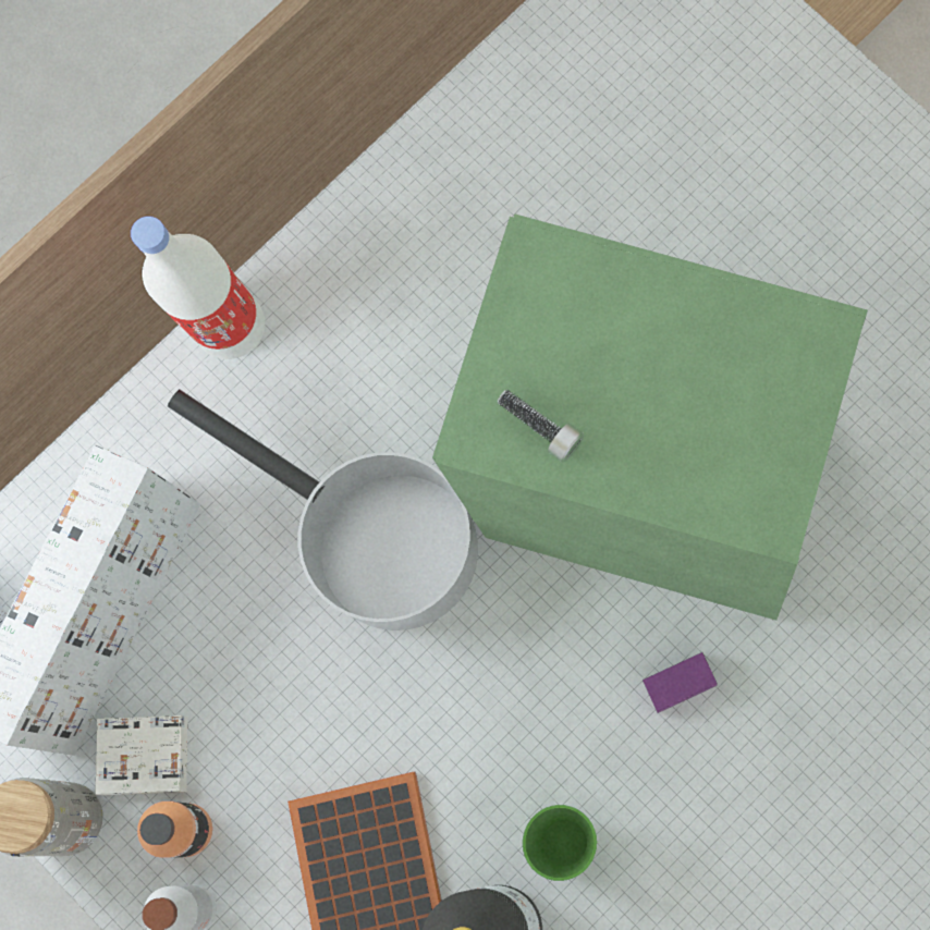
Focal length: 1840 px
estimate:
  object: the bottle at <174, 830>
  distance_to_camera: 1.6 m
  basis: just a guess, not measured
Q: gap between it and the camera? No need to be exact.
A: 1.8 m.
